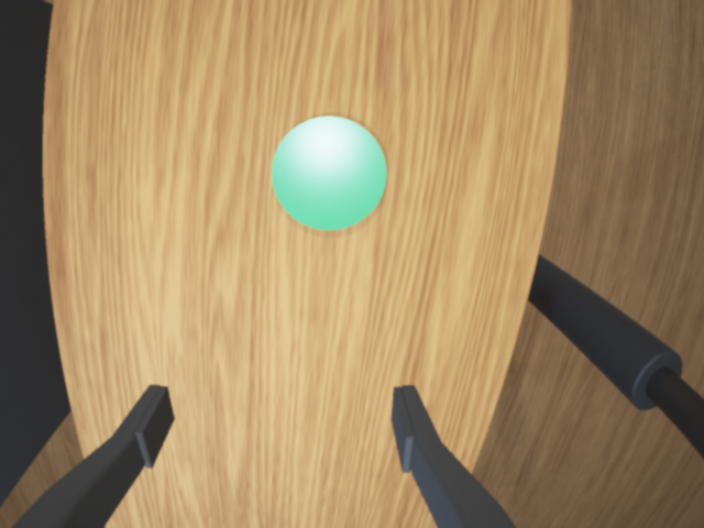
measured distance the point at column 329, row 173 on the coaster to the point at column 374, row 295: 0.125 metres.
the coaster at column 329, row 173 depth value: 0.384 metres.
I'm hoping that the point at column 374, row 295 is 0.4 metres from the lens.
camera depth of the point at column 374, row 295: 0.426 metres.
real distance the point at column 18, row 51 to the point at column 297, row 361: 0.642 metres.
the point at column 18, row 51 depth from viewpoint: 0.502 metres.
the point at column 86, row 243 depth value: 0.391 metres.
